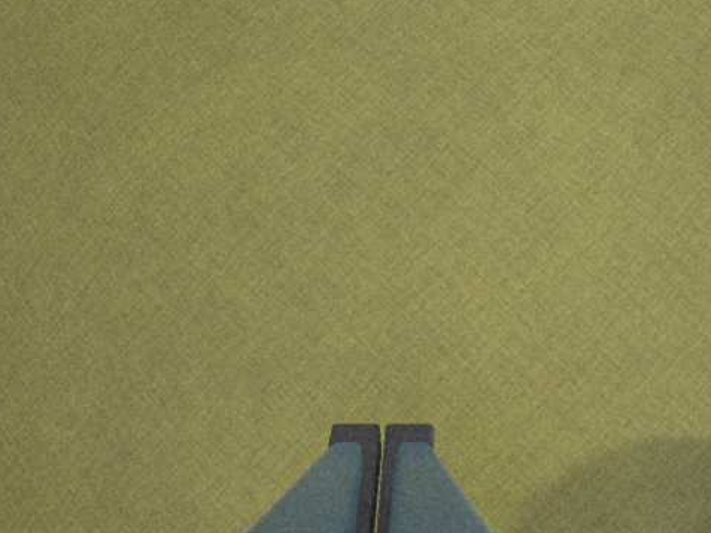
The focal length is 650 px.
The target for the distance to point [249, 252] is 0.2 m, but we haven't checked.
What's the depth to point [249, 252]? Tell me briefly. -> 0.231 m, roughly.
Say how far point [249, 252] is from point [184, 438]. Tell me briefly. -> Straight line: 0.07 m.
